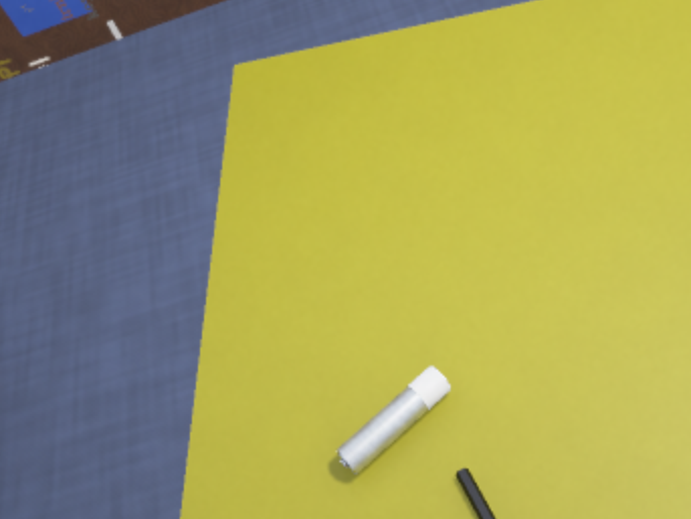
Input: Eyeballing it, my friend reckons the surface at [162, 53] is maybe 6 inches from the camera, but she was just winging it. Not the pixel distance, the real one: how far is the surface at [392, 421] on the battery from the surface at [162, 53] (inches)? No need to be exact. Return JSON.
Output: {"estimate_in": 11}
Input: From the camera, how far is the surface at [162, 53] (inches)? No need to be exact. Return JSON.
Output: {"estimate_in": 17}
